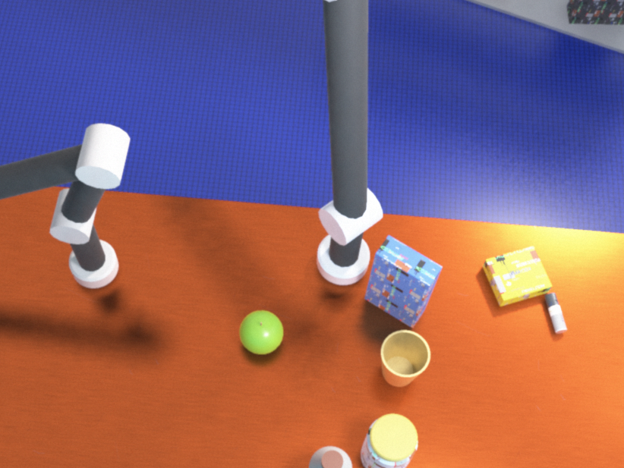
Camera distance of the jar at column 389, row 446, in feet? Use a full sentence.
The distance between the lens and the jar at column 389, row 446 is 4.2 ft.
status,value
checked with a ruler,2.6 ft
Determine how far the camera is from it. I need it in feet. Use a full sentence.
In camera coordinates, the jar at column 389, row 446 has a depth of 2.6 ft.
